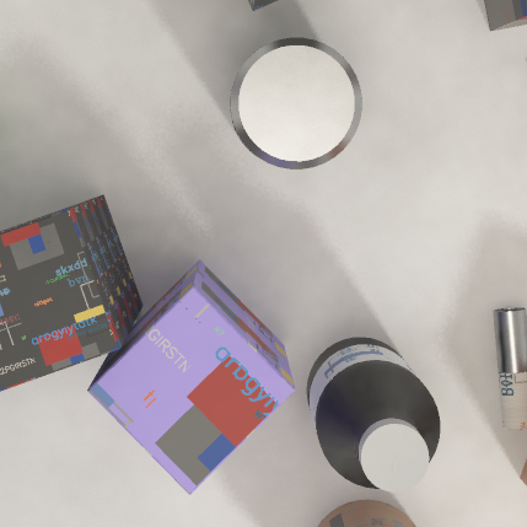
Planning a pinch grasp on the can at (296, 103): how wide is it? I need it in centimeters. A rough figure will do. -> 6
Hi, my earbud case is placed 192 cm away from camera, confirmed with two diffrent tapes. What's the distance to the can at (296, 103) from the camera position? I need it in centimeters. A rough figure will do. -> 97
